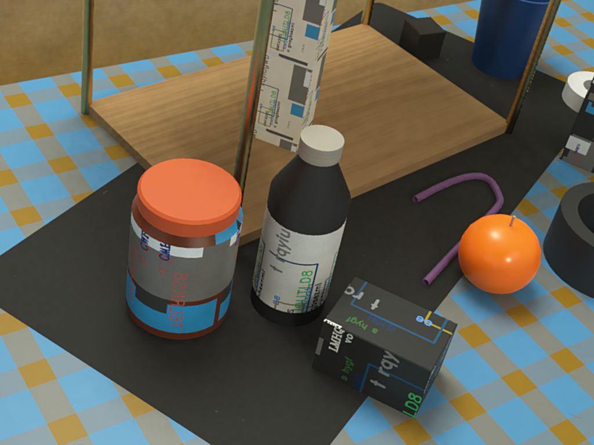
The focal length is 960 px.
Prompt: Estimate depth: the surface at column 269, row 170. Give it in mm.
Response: 848 mm from the camera.

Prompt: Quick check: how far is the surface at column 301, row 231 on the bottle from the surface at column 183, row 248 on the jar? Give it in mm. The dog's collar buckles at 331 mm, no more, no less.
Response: It comes to 85 mm.

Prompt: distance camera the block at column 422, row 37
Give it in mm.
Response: About 1044 mm from the camera.

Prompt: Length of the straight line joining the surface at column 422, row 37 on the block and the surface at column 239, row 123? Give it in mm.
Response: It's about 264 mm.

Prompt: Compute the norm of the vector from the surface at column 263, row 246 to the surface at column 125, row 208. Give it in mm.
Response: 158 mm

